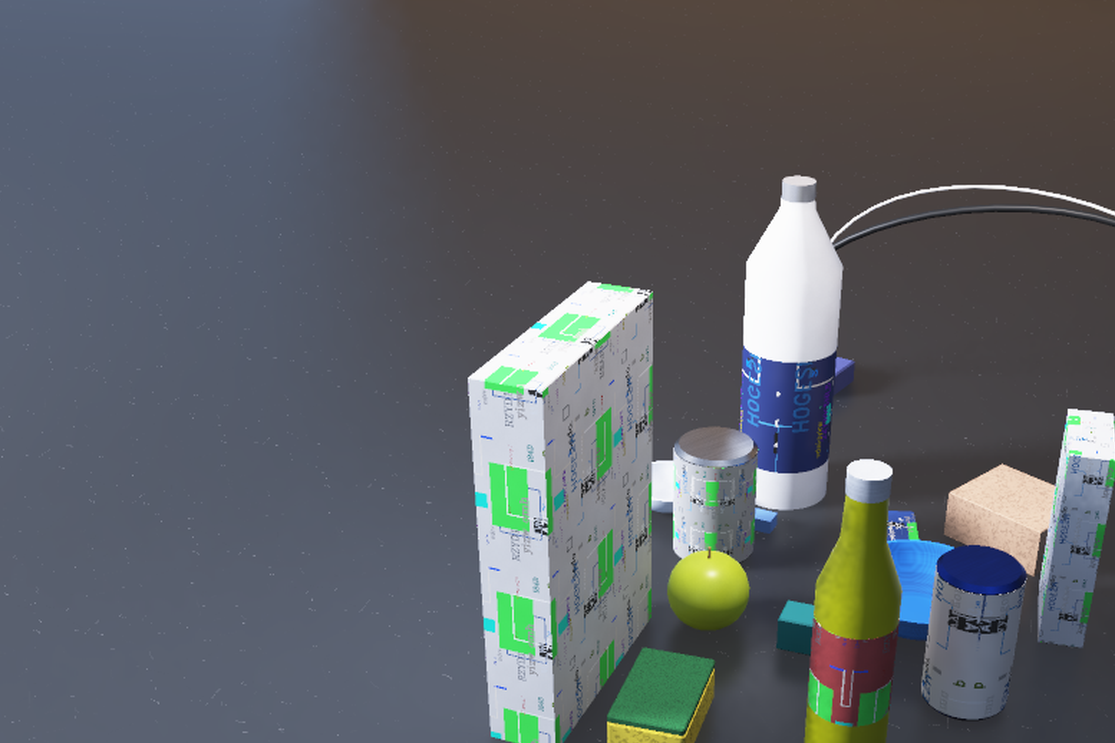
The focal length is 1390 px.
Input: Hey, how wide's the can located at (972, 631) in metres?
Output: The span of the can located at (972, 631) from edge to edge is 0.065 m.
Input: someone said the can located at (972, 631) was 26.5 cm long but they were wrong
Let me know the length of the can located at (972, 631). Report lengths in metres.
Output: The true length of the can located at (972, 631), not its pixel size, is 0.134 m.
